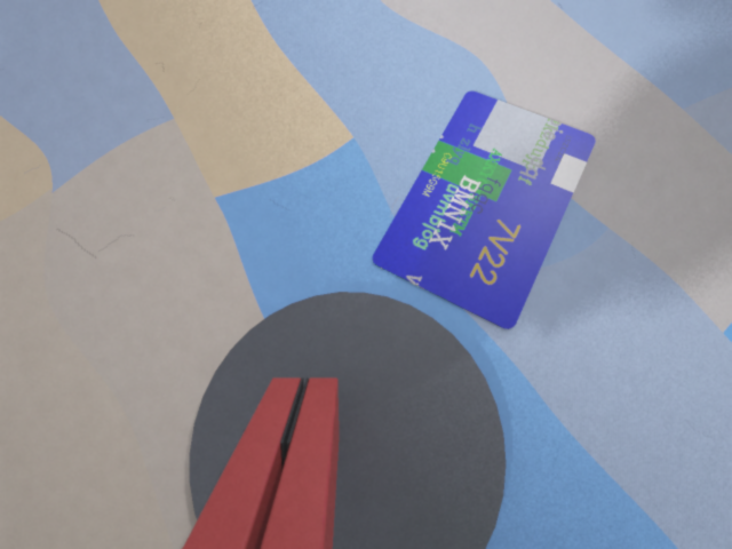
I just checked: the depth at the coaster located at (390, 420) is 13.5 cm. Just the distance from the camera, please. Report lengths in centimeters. 13.5
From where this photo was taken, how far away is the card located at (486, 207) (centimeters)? 16.3
